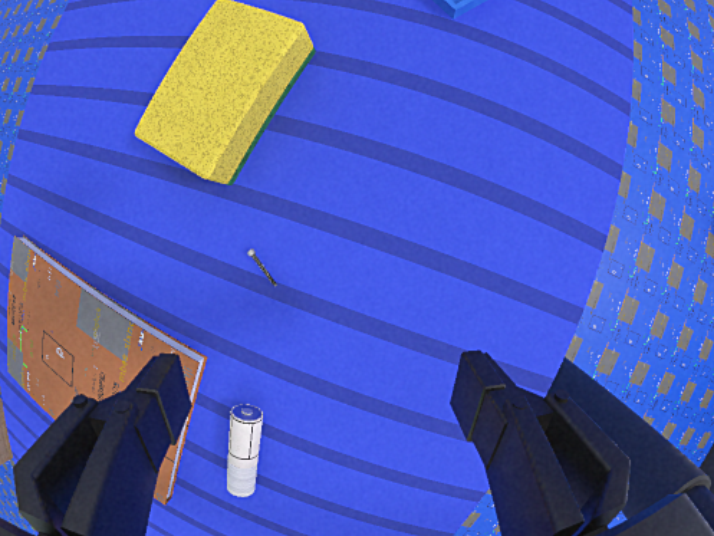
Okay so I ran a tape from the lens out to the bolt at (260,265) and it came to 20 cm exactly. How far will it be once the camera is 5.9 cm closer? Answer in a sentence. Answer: That comes to 14.1 cm.
